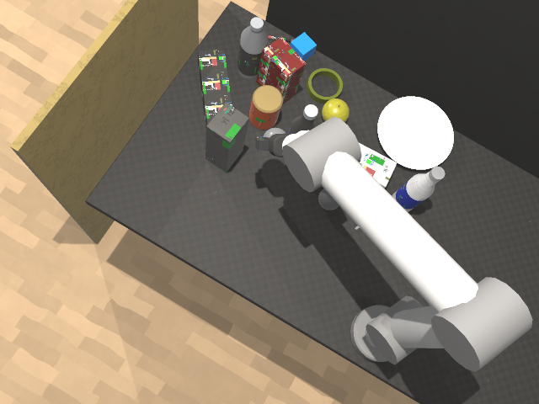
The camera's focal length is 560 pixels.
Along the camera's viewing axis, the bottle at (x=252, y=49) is 4.4 ft out.
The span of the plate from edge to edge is 0.7 ft.
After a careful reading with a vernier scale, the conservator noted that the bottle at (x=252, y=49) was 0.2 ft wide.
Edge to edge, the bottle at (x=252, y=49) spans 0.2 ft.
